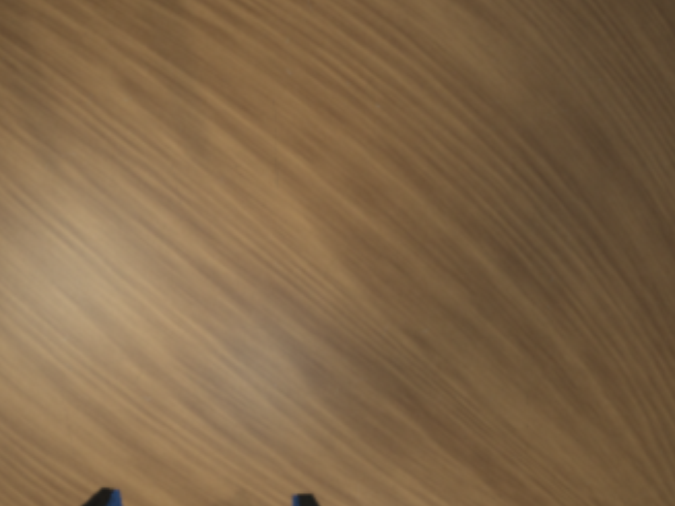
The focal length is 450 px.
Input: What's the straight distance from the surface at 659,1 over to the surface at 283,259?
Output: It comes to 26.5 centimeters.
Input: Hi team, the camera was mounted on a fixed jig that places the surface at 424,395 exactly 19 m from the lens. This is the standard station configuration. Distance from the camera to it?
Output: That 19 m doesn't fit this picture. I'd estimate 19 centimeters.
